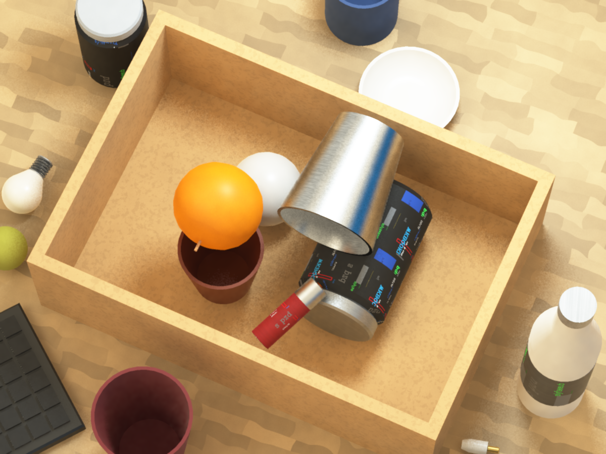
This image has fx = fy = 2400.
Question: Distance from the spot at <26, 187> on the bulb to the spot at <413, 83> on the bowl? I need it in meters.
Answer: 0.37 metres.

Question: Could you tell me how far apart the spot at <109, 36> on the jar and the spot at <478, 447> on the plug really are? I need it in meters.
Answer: 0.49 metres.

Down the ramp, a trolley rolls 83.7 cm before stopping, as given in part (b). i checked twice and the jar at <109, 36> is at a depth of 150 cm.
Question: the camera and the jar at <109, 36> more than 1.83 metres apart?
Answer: No.

